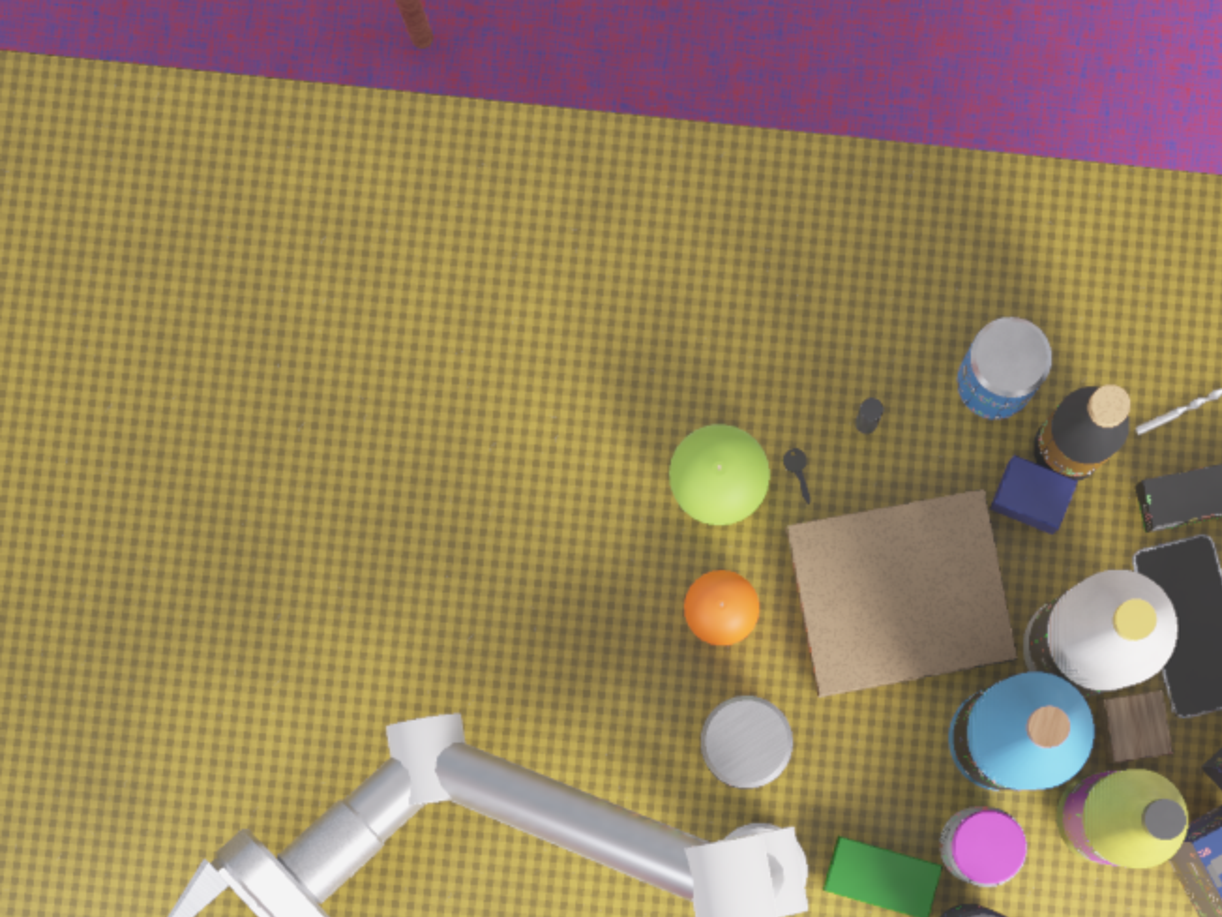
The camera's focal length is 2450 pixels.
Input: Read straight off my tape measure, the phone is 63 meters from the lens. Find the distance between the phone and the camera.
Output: About 2.08 meters, going by the photo. Is 63 meters a typo?
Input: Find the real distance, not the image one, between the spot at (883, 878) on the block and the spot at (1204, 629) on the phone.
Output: 0.35 meters
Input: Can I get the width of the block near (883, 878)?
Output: 0.05 meters
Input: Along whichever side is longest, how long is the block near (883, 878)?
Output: 0.09 meters
